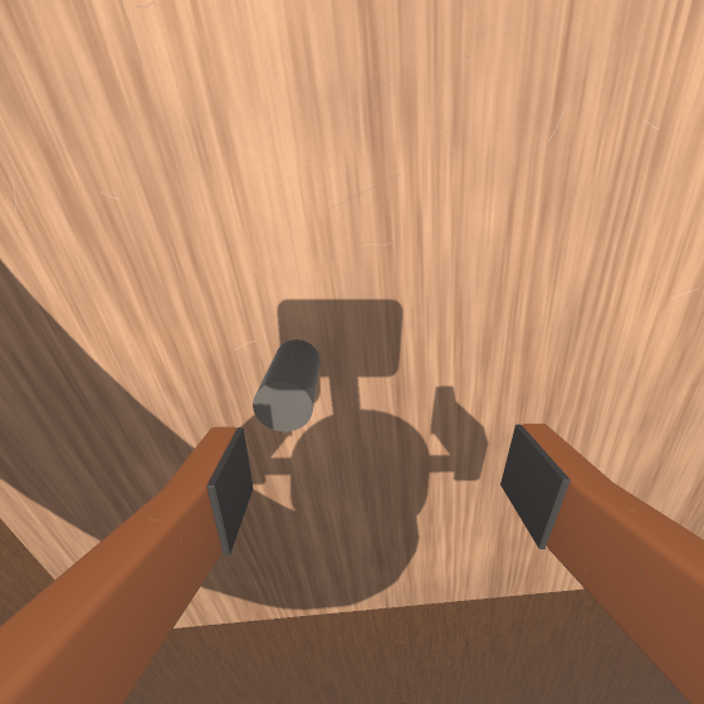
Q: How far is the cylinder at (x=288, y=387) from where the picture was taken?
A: Somewhere near 11.8 cm.
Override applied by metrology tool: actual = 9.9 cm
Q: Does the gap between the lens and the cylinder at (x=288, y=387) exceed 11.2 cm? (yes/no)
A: No
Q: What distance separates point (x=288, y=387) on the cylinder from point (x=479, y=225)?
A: It comes to 9.3 cm.
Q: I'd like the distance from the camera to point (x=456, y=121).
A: The depth is 10.1 cm.
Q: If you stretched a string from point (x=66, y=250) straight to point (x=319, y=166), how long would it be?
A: 10.1 cm
